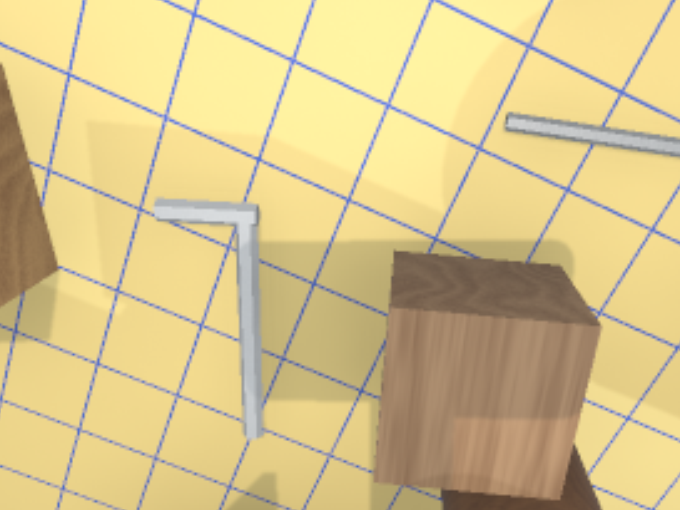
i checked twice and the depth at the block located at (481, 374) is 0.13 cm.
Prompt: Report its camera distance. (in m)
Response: About 0.13 m, going by the photo. Is 0.13 cm a typo?

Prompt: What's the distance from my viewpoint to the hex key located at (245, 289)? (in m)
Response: about 0.167 m

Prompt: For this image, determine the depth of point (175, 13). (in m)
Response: about 0.158 m

